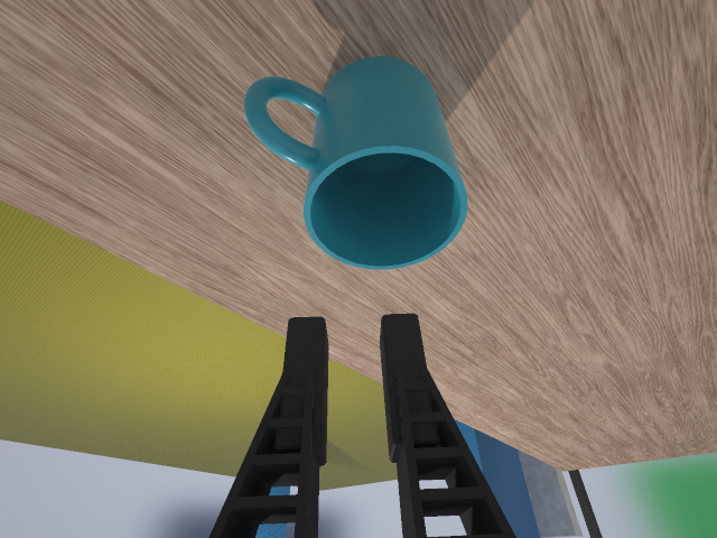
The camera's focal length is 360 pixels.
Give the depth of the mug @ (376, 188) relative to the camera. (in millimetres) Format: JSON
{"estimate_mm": 235}
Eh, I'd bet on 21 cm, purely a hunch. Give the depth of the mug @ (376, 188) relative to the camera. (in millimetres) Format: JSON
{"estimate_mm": 235}
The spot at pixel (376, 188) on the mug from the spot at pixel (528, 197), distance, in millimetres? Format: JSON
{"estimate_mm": 120}
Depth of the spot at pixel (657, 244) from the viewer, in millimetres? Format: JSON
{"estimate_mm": 310}
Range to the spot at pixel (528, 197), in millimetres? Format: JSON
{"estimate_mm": 269}
